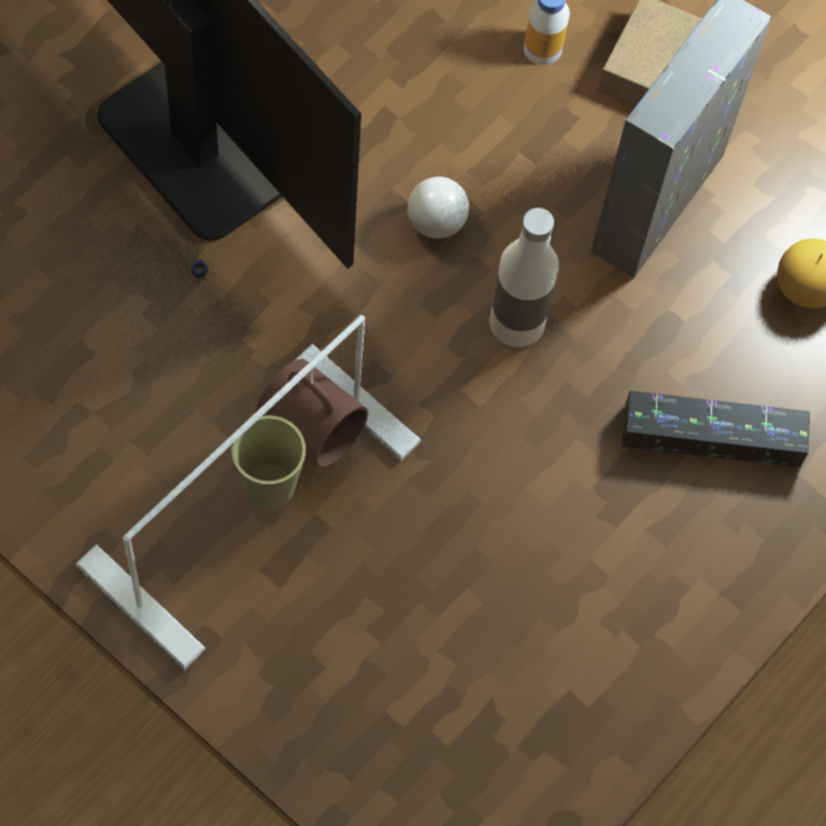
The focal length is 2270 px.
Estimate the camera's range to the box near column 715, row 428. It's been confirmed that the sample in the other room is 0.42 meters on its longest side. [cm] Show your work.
Actual size ~ 19.1 cm
Edges: (624, 418), (808, 439)
Apparent size = sqrt((808 - 624)**2 + (439 - 418)**2) = 185 px
Distance from the camera = focal length * actual size / apparent size = 2270 * 19.1 / 185 = 234.4 cm
